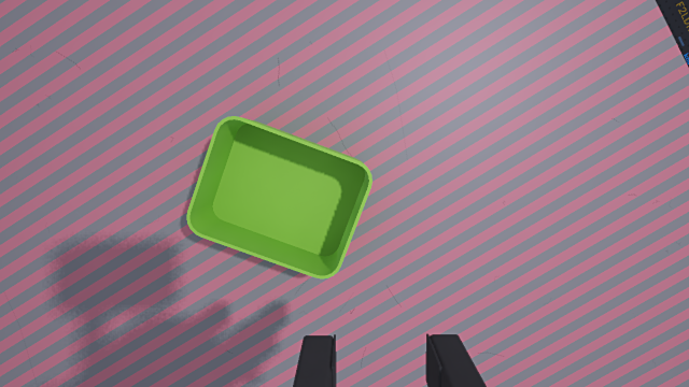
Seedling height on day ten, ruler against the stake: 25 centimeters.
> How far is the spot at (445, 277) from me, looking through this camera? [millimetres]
328 mm
